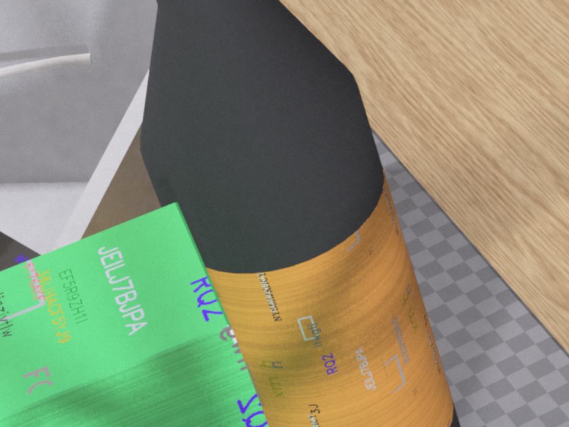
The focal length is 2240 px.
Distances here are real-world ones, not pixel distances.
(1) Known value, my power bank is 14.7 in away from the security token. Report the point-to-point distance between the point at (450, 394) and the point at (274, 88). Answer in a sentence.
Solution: A string stretched from the point at (450, 394) to the point at (274, 88) would measure 6.7 in.
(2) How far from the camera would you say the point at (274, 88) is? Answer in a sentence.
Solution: The camera is separated from the point at (274, 88) by 28.1 in.
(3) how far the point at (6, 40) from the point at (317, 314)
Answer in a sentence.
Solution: The segment joining the point at (6, 40) and the point at (317, 314) has a length of 12.6 in.
